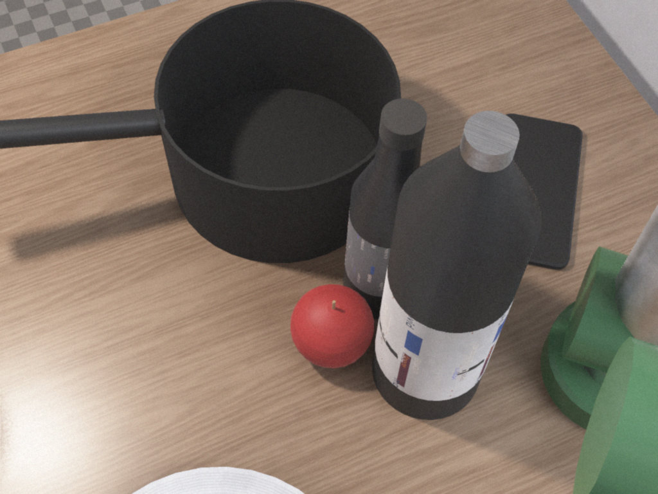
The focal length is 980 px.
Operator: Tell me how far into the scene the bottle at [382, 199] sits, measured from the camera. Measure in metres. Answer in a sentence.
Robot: The bottle at [382, 199] sits 0.685 meters from the camera.
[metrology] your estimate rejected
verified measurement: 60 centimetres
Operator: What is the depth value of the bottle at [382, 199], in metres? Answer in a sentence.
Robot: The distance from the camera to the bottle at [382, 199] is 0.6 meters.
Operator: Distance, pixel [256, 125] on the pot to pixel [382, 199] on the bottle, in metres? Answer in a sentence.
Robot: A string stretched from pixel [256, 125] on the pot to pixel [382, 199] on the bottle would measure 0.232 meters.
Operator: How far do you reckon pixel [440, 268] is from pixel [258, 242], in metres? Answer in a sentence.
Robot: Pixel [440, 268] and pixel [258, 242] are 0.234 meters apart.
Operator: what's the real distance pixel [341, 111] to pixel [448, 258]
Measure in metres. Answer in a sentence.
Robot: The direct distance between pixel [341, 111] and pixel [448, 258] works out to 0.336 meters.
